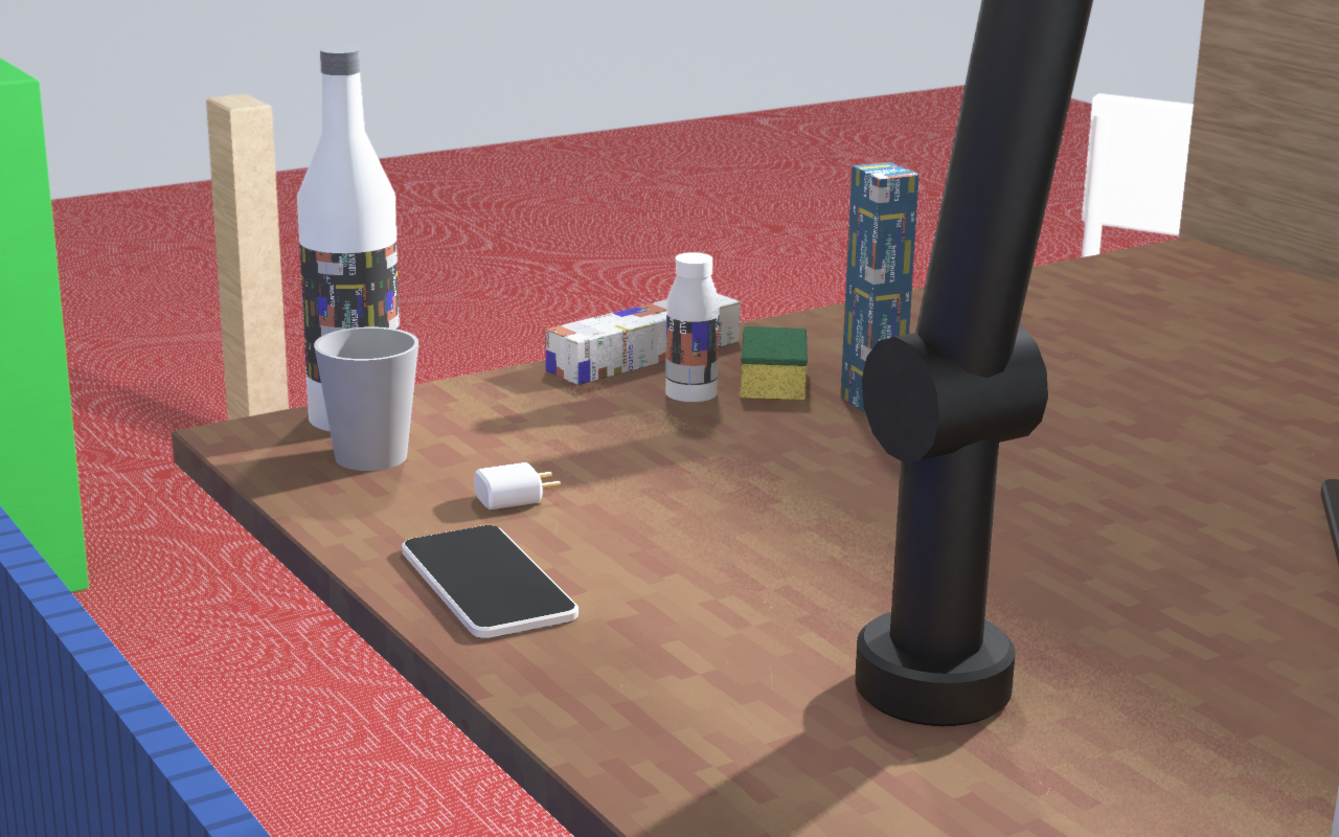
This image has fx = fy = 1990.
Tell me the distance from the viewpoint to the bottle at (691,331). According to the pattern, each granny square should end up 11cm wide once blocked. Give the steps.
Real size ~ 4.3 cm
Edges: (666, 327), (717, 327)
Apparent size = 717 - 666 = 51 px
Depth = focal length * real size / apparent size = 1990 * 4.3 / 51 = 167.8 cm
